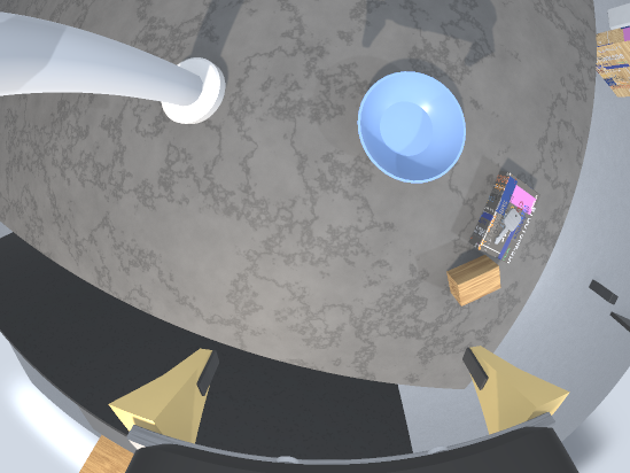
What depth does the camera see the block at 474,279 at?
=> roughly 301 millimeters
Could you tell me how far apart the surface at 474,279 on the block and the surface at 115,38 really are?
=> roughly 665 millimeters
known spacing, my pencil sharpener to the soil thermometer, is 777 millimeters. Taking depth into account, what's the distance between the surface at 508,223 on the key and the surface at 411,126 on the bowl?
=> roughly 185 millimeters
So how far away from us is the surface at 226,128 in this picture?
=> roughly 301 millimeters
